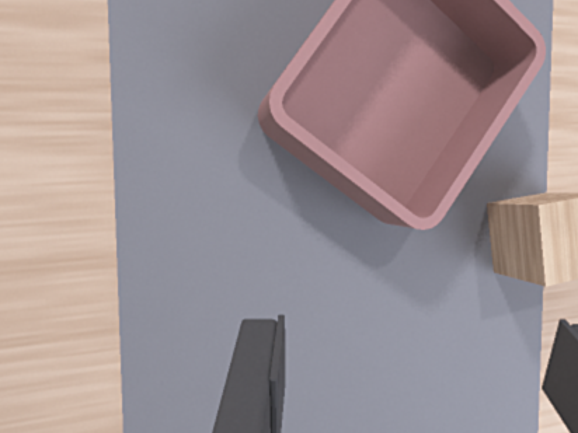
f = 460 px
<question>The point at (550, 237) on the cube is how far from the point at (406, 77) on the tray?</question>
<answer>133 mm</answer>
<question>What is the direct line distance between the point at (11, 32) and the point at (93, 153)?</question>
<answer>70 mm</answer>
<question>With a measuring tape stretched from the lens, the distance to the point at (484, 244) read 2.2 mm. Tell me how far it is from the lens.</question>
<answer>Roughly 309 mm. The 2.2 mm figure must have the wrong number or unit.</answer>
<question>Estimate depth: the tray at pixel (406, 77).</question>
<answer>288 mm</answer>
